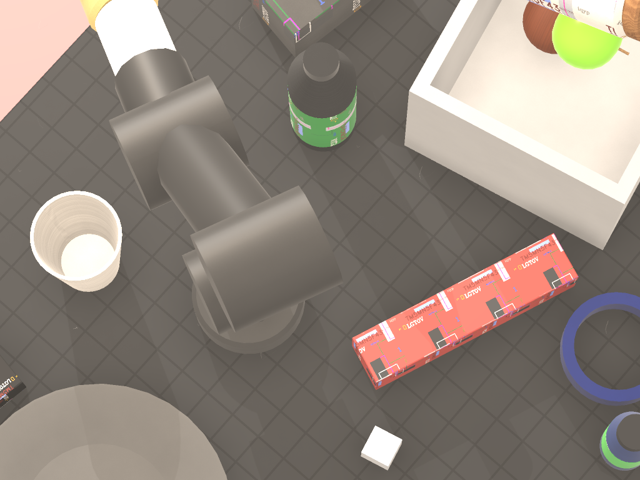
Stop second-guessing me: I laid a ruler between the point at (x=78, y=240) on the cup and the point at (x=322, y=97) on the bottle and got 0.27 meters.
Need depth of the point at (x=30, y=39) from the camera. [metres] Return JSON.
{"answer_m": 3.02}
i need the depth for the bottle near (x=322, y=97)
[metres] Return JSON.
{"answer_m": 1.95}
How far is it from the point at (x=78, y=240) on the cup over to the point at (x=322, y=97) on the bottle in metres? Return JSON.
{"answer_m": 0.27}
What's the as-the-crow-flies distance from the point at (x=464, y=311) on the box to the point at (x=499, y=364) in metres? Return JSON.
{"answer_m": 0.06}
